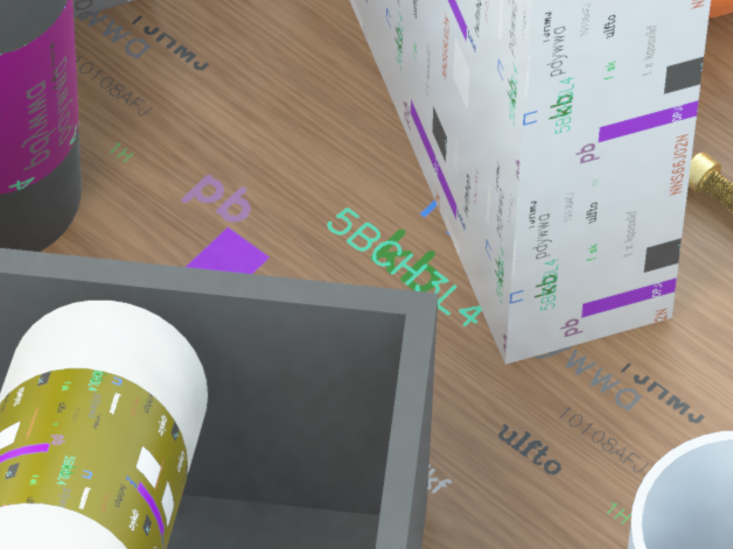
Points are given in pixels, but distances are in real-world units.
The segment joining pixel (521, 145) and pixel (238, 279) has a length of 10 centimeters.
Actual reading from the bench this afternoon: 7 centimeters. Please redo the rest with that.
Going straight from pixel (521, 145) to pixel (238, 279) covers 7 centimeters.
